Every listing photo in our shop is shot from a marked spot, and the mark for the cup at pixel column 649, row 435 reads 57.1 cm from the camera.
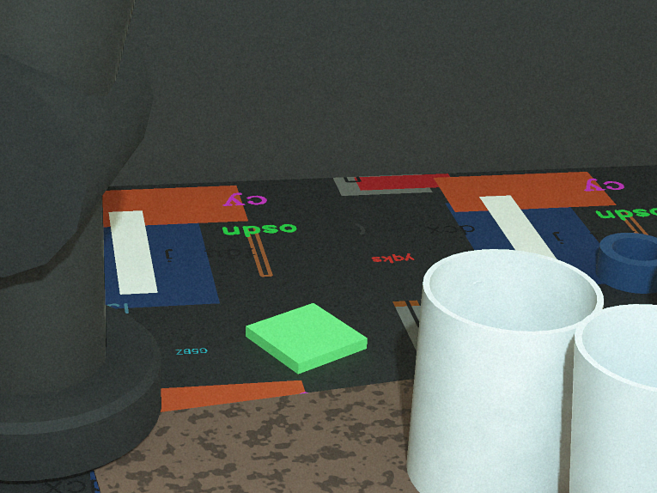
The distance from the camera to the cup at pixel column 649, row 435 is 57.1 cm.
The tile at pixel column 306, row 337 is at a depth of 79.2 cm.
